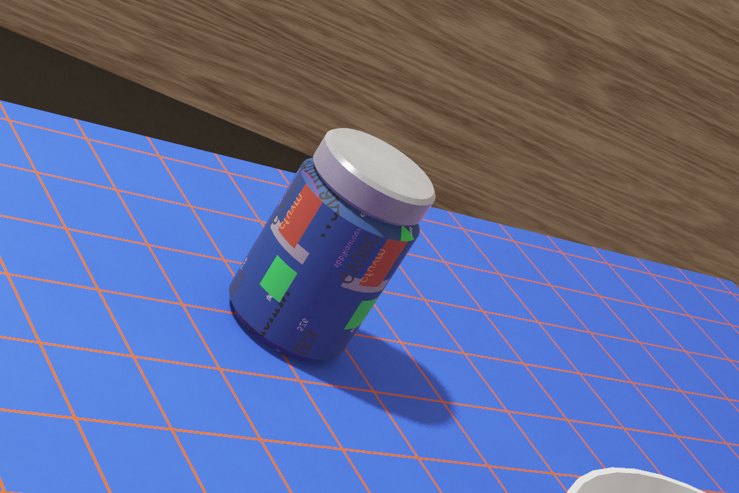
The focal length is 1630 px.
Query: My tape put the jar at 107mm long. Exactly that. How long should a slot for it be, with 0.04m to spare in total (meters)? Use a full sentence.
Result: Going by the figure you gave, it's 0.147m.
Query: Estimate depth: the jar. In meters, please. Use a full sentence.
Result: Relative to the camera, the jar sits at a depth of 0.712m.
